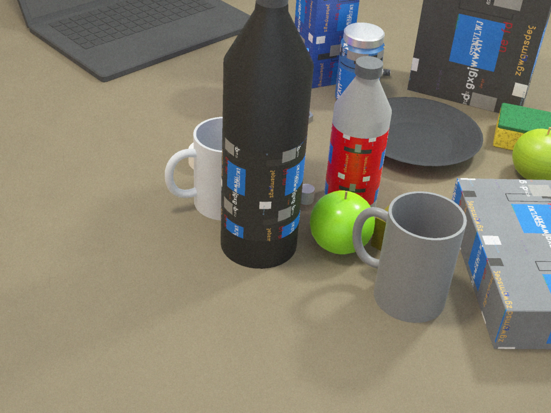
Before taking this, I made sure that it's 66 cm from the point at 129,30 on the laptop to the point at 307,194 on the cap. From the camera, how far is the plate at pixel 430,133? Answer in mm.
1447 millimetres.

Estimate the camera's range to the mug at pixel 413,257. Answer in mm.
1008 millimetres.

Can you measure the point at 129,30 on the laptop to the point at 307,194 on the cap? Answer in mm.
660 millimetres.

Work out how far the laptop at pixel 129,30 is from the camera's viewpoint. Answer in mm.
1680 millimetres.

